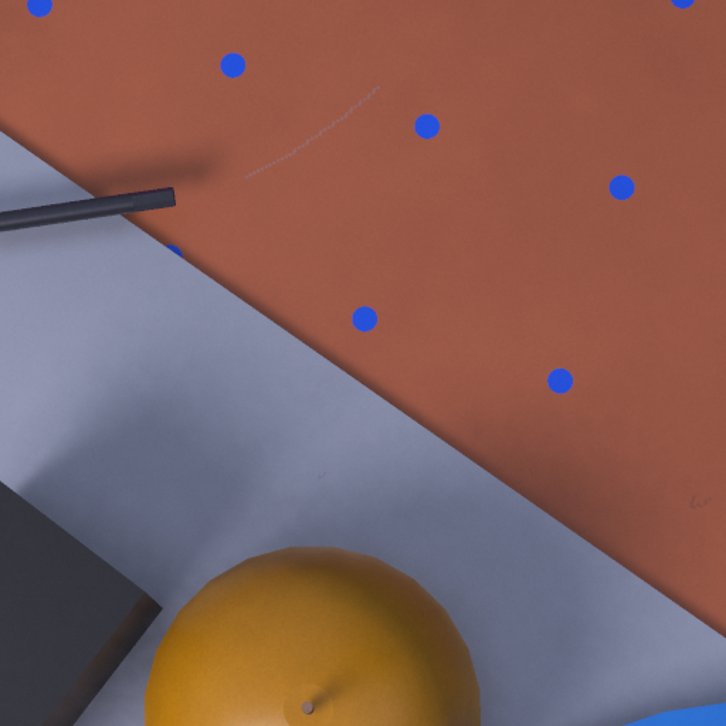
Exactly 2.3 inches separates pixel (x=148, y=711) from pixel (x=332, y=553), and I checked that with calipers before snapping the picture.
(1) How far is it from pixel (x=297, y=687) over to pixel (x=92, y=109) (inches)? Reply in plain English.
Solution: In the real scene, pixel (x=297, y=687) and pixel (x=92, y=109) are separated by 7.1 inches, point to point.
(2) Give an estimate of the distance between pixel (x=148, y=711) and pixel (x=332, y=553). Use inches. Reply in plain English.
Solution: The Euclidean distance from pixel (x=148, y=711) to pixel (x=332, y=553) measures 2.3 inches.
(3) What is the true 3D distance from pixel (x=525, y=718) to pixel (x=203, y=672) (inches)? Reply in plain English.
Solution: The Euclidean distance from pixel (x=525, y=718) to pixel (x=203, y=672) measures 4.1 inches.
